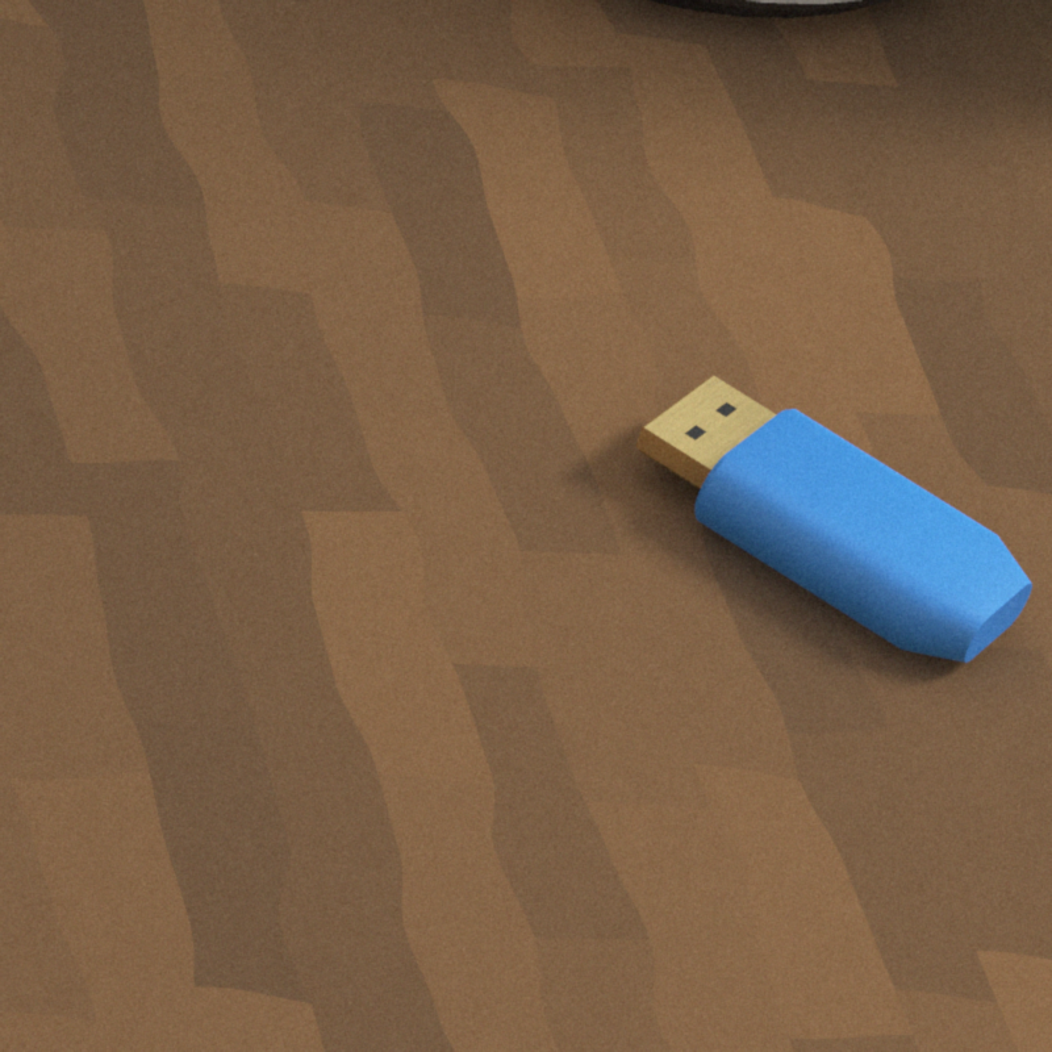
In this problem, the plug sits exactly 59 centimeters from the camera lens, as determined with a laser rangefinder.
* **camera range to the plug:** 59 centimeters
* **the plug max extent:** 4.2 centimeters
